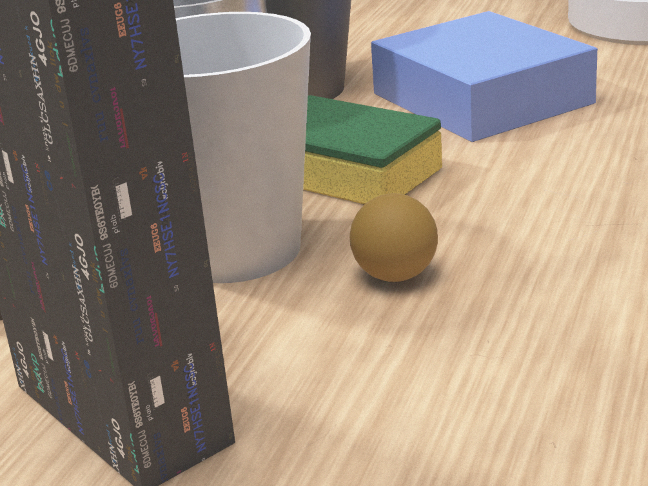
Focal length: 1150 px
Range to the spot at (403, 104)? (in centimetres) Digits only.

71.1

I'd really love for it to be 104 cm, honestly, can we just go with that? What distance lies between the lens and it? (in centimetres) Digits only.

71.1

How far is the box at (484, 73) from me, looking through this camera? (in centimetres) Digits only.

65.3

